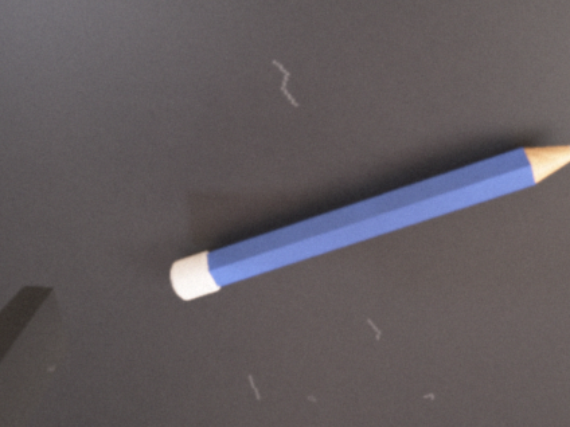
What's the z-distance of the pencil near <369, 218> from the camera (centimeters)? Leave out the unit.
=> 12
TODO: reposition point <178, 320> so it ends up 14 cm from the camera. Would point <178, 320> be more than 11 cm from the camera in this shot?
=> Yes
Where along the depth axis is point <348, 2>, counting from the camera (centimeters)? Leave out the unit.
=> 11
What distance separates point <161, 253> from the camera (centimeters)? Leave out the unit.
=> 14
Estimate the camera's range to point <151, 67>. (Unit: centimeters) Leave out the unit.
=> 12
